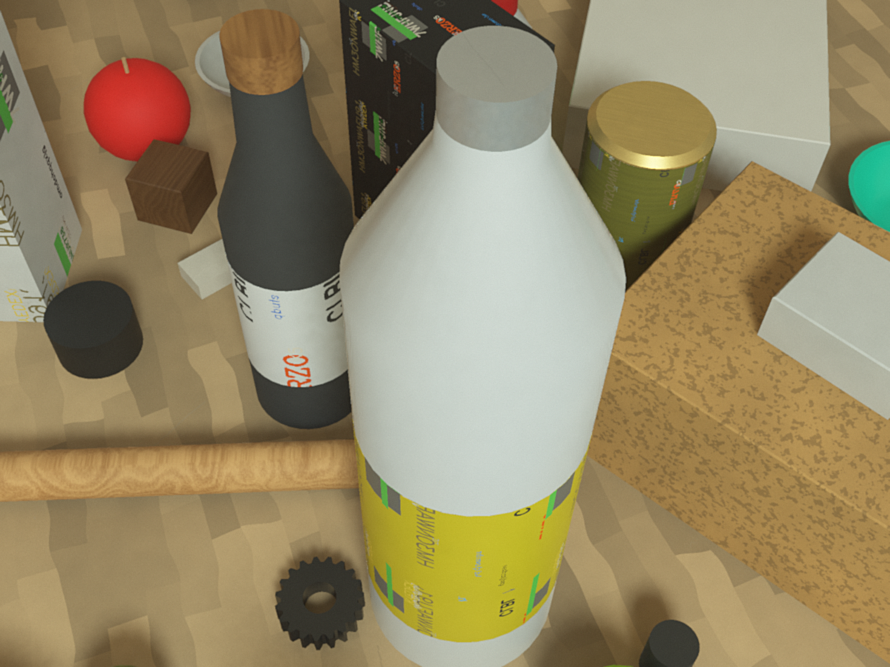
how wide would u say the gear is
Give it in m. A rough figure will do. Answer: 0.04
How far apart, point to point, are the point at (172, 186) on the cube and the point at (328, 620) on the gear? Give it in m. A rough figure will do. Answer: 0.28
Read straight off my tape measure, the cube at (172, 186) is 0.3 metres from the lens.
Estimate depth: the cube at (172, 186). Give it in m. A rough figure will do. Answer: 0.3
